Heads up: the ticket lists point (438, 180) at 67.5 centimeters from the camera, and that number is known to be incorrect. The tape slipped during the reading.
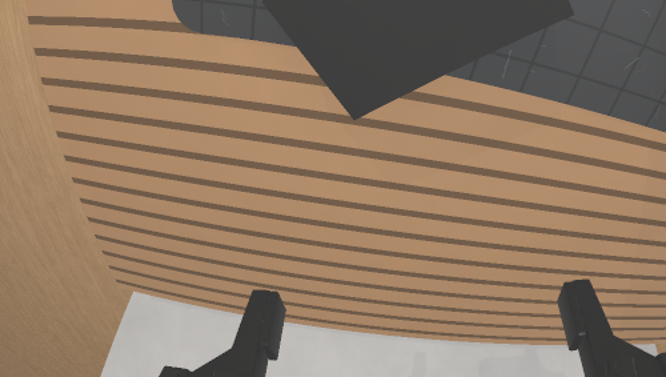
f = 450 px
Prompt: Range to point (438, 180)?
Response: About 22.2 centimeters

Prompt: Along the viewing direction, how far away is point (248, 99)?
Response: About 20.5 centimeters

